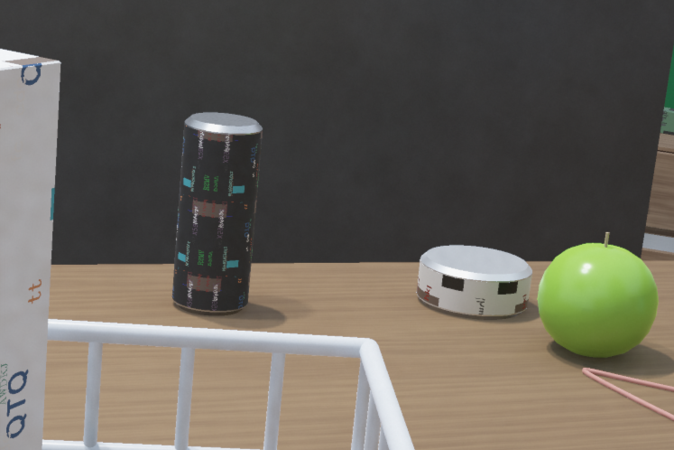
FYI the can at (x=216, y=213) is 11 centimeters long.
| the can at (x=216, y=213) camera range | 85 centimeters |
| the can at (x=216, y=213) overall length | 11 centimeters |
